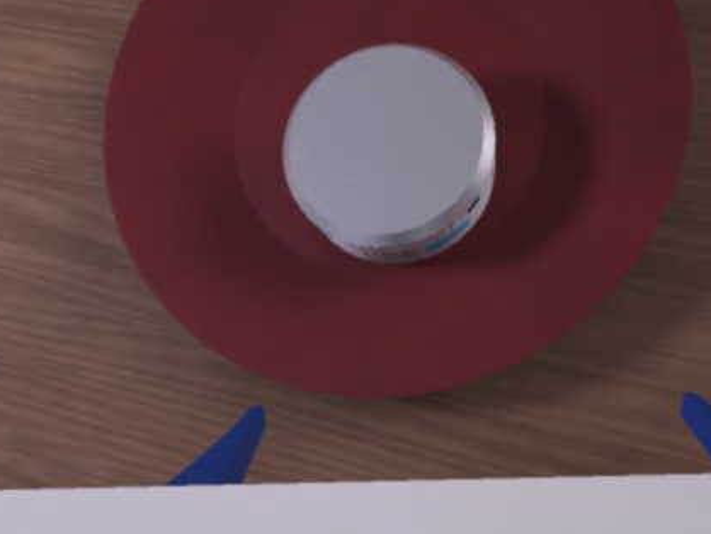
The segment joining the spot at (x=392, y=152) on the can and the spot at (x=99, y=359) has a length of 170 mm.
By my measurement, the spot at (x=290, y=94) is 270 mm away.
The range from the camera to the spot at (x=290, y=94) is 270 mm.
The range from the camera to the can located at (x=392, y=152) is 213 mm.
